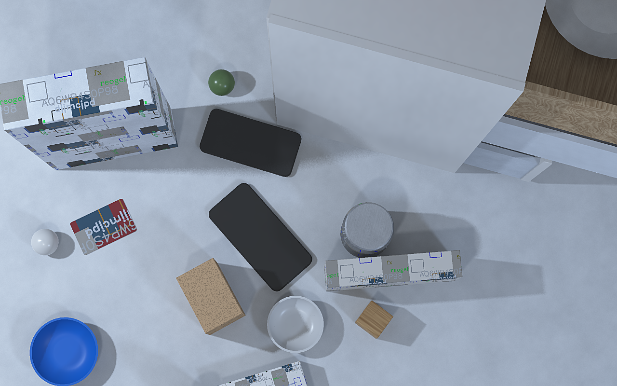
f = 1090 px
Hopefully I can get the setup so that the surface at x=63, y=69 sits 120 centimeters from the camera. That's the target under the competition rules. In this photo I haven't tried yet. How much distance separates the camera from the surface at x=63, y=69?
about 165 centimeters
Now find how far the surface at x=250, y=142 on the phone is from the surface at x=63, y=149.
about 28 centimeters
